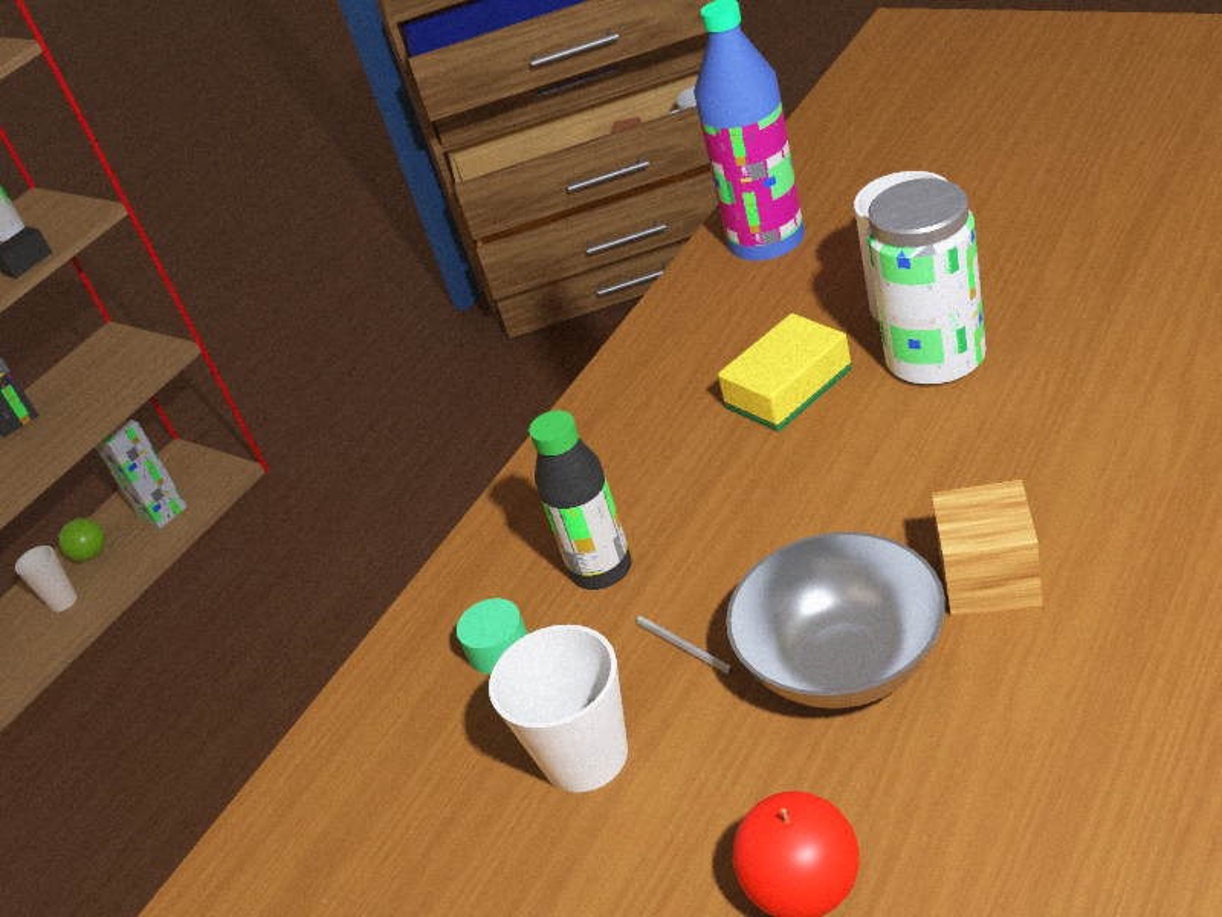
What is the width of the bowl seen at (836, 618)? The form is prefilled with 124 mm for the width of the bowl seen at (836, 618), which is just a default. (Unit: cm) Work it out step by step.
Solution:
Distance ≈ 89.1 cm
Edges: (726, 619), (943, 619)
Span in the image = 943 − 726 = 217 px
Focal length ≈ 1450 px
Physical span = distance × span in the image / focal length = 89.1 × 217 / 1450 = 13.3 cm
